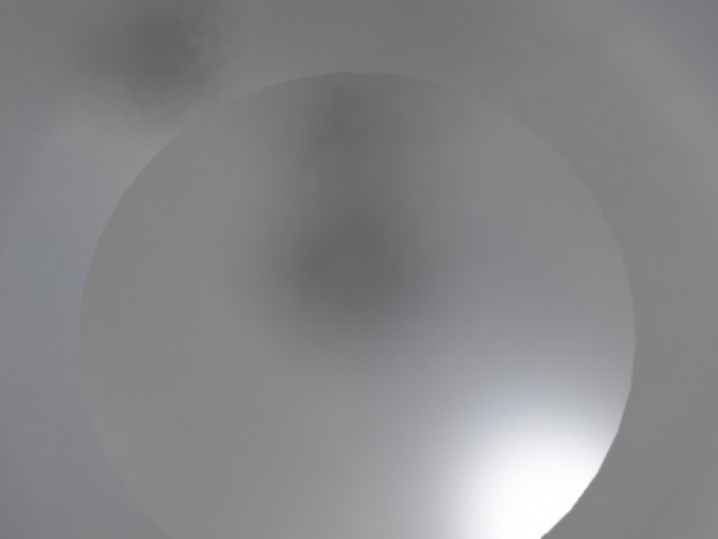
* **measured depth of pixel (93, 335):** 19.5 centimeters
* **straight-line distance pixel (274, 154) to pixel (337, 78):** 2.4 centimeters
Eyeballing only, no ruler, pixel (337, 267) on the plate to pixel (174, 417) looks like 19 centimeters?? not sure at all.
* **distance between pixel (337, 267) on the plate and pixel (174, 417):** 6.1 centimeters
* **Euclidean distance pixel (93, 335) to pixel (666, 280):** 15.2 centimeters
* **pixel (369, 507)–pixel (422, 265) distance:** 7.1 centimeters
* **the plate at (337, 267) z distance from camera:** 19.4 centimeters
